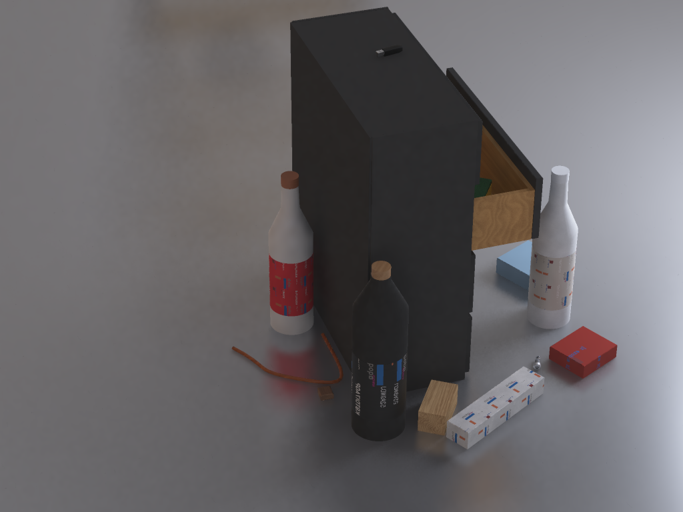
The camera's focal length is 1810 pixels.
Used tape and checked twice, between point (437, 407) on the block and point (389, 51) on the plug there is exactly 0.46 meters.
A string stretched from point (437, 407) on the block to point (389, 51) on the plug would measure 0.46 meters.
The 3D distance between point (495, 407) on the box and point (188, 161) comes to 0.79 meters.
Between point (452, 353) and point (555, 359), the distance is 0.15 meters.
